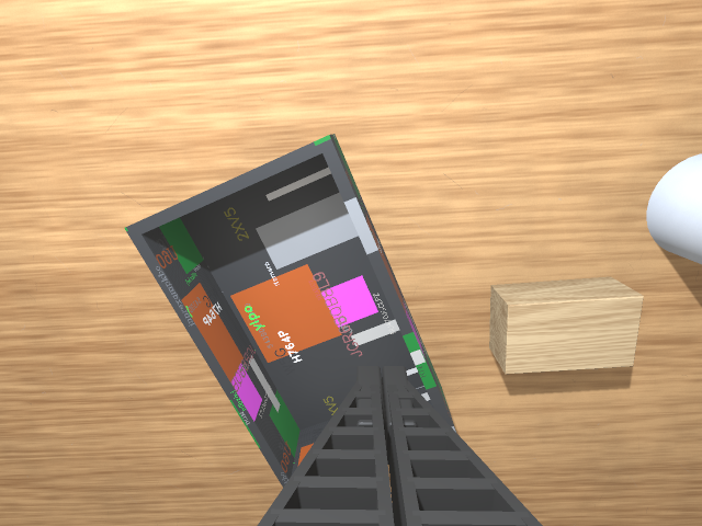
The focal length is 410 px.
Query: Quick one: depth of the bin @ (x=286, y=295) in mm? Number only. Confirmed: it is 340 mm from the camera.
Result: 340
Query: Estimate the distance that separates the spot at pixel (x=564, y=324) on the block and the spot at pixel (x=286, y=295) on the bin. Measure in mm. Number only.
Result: 215
